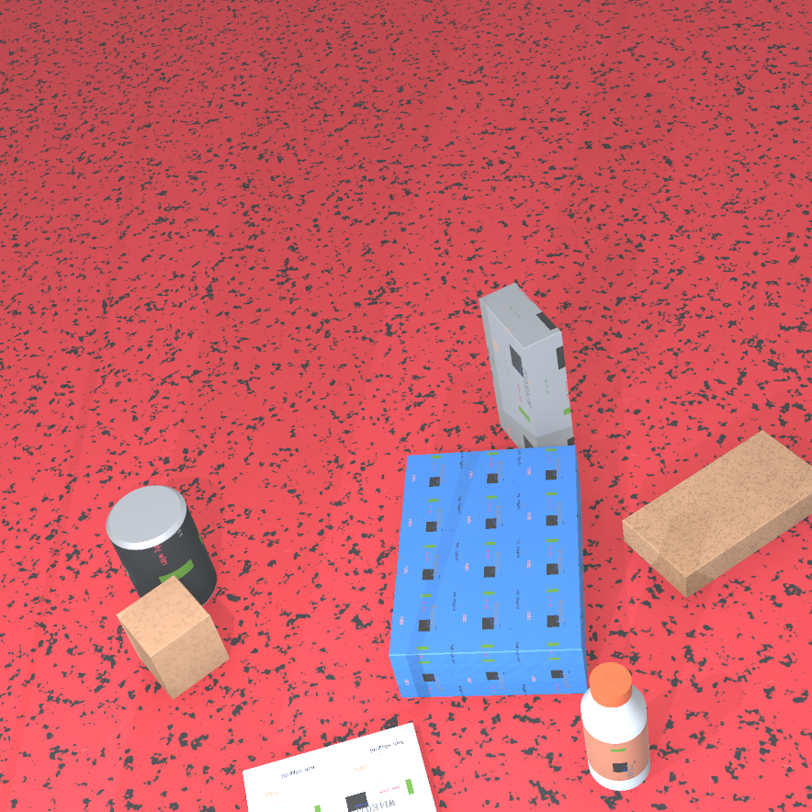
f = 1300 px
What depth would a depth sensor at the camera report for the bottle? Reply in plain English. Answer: It's about 940mm away.
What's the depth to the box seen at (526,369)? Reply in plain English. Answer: The camera is 1138mm from the box seen at (526,369).
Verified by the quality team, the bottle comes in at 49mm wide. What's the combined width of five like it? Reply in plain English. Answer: It works out to 245mm.
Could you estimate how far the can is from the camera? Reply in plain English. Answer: 1190mm.
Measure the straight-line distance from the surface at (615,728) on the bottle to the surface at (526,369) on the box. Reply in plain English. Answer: Straight line: 351mm.
